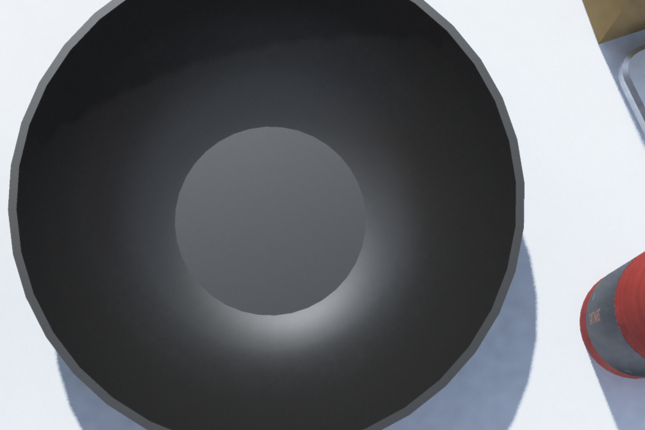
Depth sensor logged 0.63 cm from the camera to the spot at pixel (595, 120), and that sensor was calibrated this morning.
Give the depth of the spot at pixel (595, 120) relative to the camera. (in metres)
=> Roughly 0.633 metres. The 0.63 cm figure must have the wrong number or unit.
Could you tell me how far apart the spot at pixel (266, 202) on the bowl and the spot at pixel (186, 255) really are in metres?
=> 0.037 metres
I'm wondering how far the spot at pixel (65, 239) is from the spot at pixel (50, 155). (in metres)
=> 0.031 metres
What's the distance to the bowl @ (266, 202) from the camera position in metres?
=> 0.623 metres
